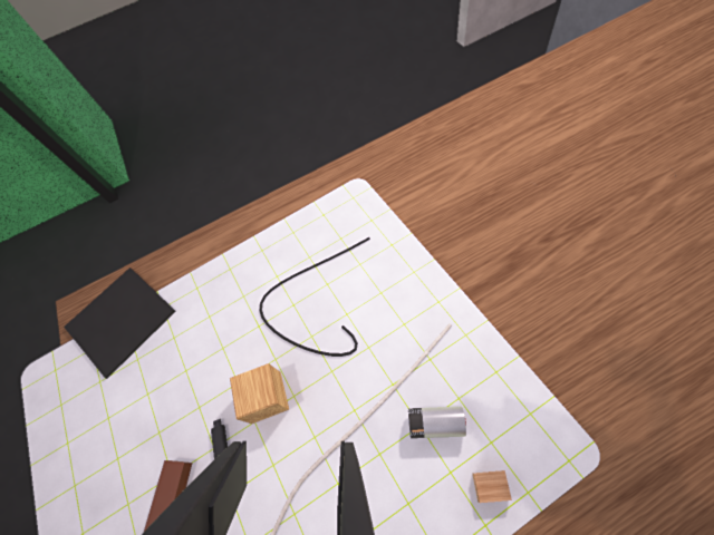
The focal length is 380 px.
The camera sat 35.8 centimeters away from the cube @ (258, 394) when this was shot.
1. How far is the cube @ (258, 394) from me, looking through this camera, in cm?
35.8 centimeters.
